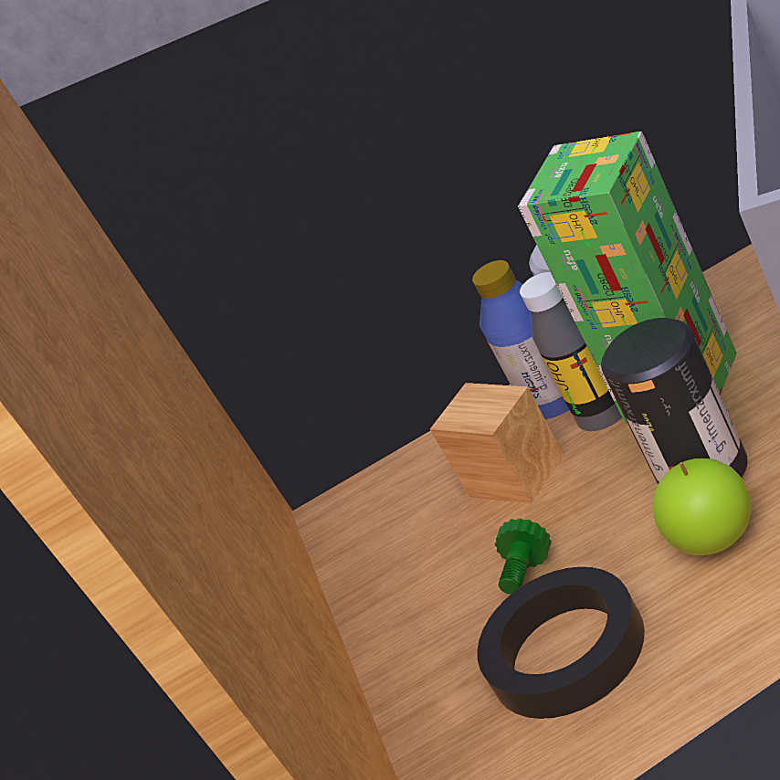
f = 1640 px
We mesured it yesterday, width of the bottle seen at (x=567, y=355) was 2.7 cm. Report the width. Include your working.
Actual size = 2.7 cm (given)
So the width is 2.7 cm.
